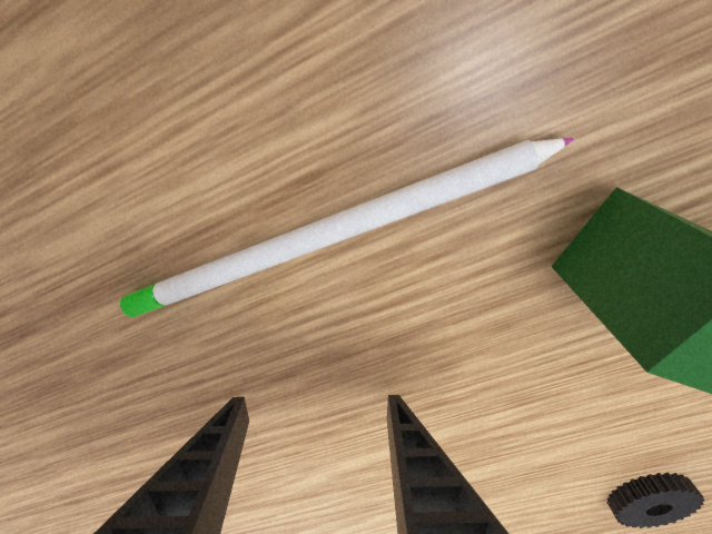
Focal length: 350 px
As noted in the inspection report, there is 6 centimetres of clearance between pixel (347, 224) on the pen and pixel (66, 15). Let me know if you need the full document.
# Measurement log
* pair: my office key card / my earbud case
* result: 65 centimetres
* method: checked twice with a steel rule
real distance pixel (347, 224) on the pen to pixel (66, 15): 6 centimetres
